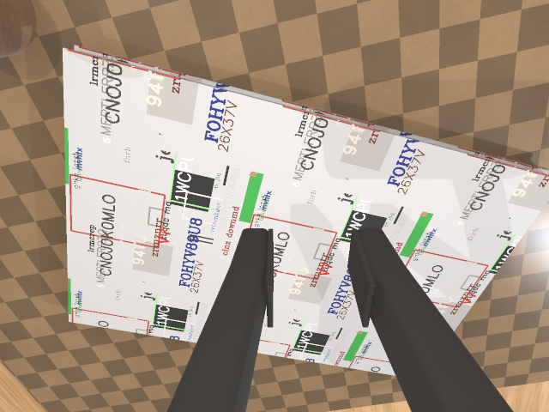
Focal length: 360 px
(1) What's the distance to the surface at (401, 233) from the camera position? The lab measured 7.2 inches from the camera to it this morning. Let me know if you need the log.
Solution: 7.2 inches.
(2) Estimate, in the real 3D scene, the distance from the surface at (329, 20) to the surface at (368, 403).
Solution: ~10.2 inches.
